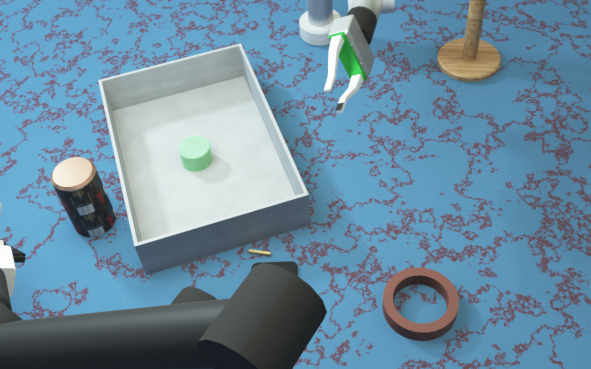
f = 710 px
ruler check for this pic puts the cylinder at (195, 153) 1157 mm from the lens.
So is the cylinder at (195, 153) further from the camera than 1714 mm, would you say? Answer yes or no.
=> no
